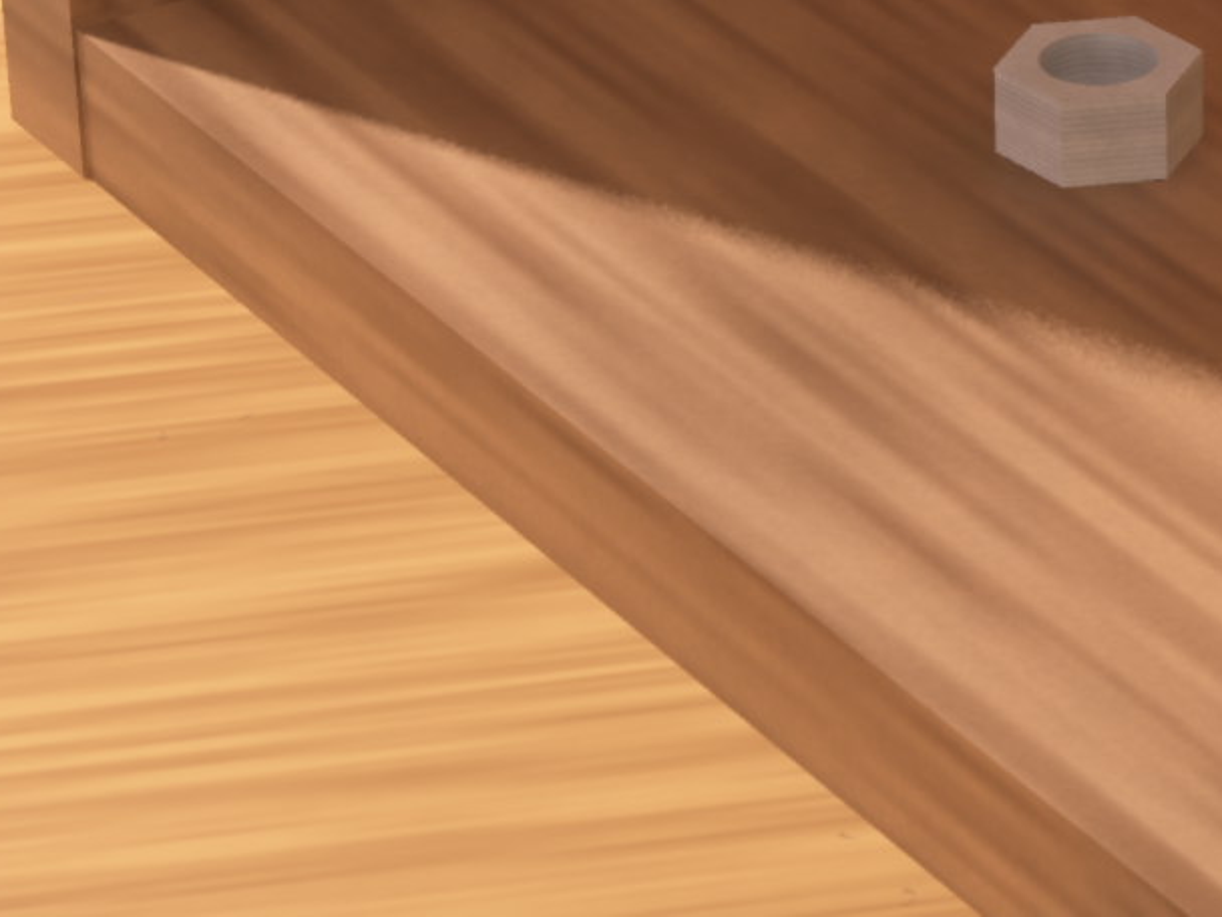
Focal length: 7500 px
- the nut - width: 0.02 m
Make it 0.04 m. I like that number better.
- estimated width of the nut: 0.02 m
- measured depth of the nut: 0.65 m
